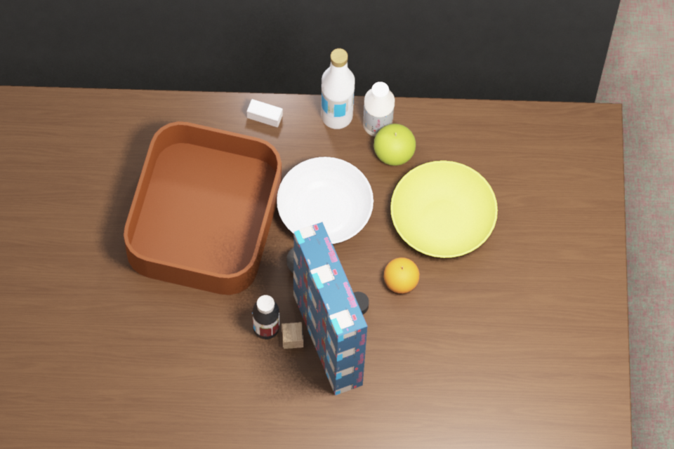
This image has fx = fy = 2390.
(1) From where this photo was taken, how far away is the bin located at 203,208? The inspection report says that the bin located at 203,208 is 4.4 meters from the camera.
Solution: 4.4 meters
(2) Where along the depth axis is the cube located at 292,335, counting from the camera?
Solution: 4.26 meters
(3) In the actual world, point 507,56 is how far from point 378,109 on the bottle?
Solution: 0.59 meters
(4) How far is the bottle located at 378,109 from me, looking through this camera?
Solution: 4.38 meters
